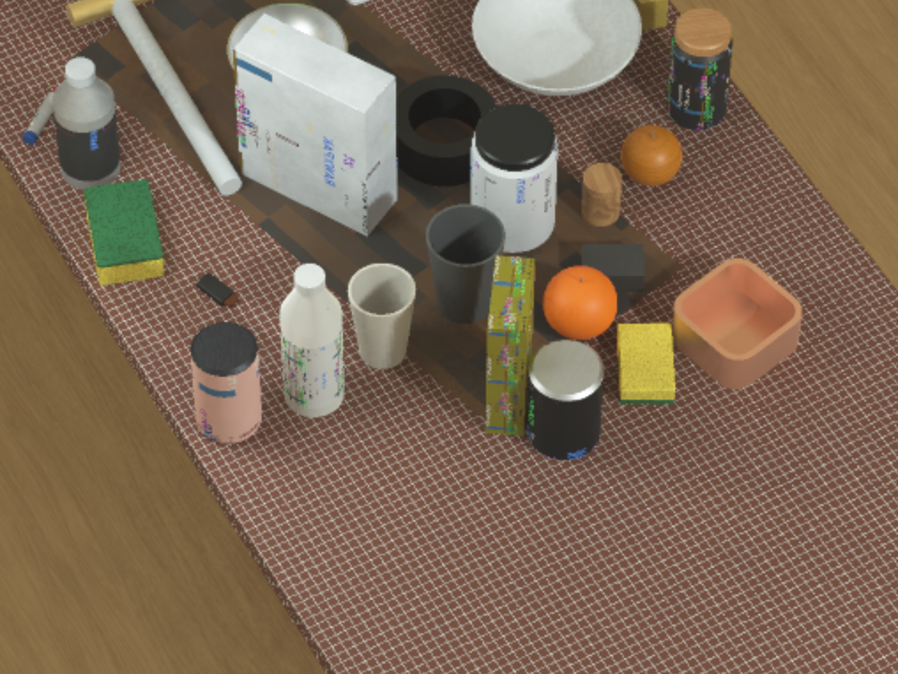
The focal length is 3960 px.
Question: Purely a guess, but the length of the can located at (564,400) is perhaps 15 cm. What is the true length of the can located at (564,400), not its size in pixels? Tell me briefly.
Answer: around 12 cm

